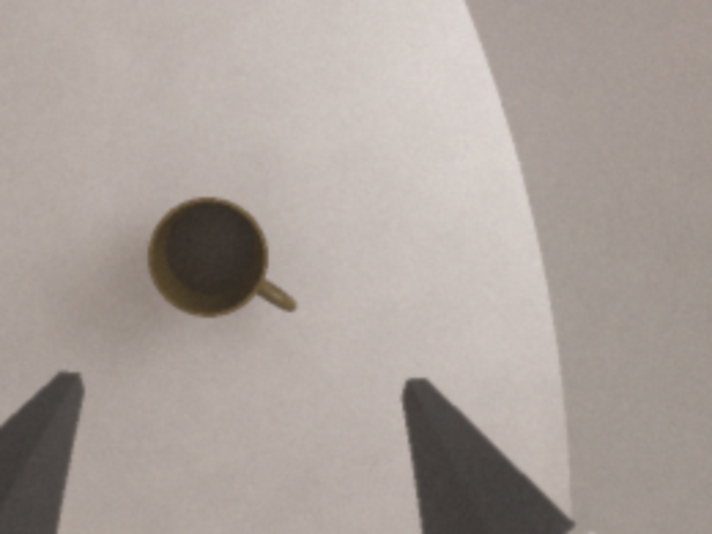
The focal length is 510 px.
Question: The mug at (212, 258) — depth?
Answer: Estimated at 409 millimeters.

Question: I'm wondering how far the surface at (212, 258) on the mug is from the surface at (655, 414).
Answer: Just about 1694 millimeters.

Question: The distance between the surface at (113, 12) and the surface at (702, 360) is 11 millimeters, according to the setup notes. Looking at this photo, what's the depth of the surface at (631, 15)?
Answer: The depth is 1375 millimeters.

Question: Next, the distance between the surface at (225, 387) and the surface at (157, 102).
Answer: approx 252 millimeters

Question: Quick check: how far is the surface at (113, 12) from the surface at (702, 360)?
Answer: 11 millimeters can't be right. It looks like about 1995 millimeters.

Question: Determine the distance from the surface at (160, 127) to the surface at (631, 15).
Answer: Estimated: 1608 millimeters.

